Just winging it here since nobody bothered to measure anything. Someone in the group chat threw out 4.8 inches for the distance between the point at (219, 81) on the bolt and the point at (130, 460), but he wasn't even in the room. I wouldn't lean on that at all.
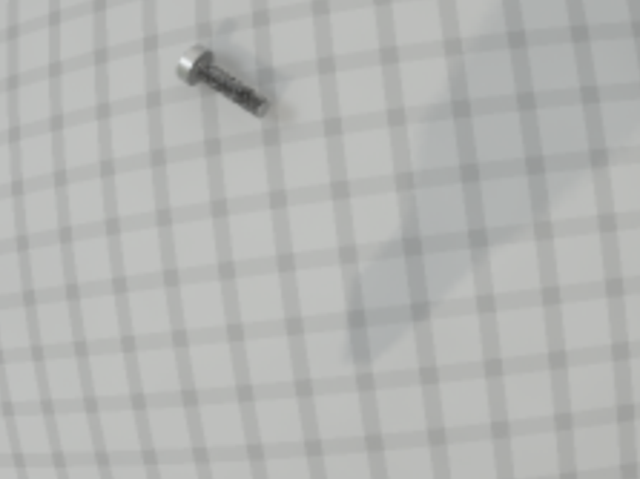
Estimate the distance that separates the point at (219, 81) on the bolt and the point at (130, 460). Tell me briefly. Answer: My estimate is 3.8 inches.
